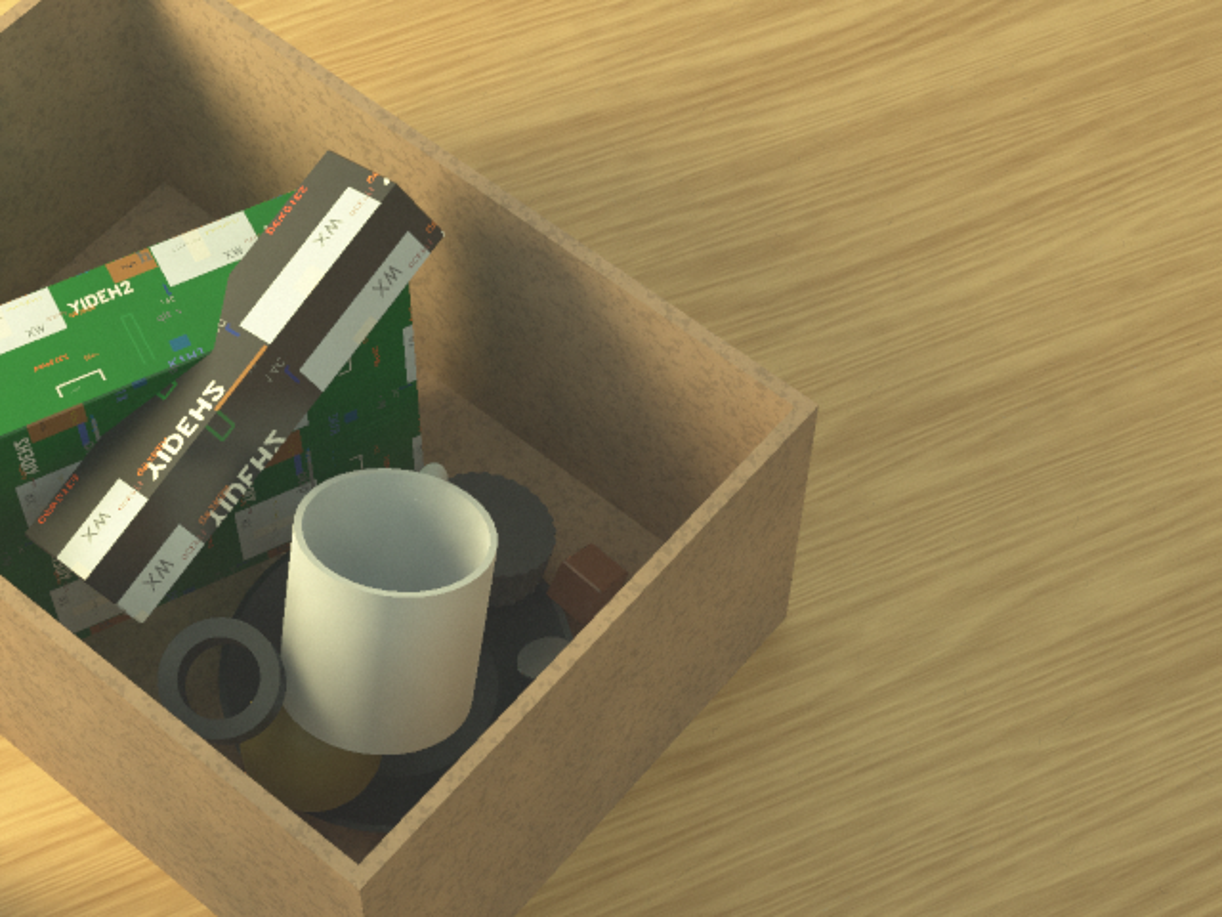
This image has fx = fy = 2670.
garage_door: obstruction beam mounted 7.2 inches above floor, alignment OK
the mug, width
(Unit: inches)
2.9 inches
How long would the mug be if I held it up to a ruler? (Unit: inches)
4.4 inches
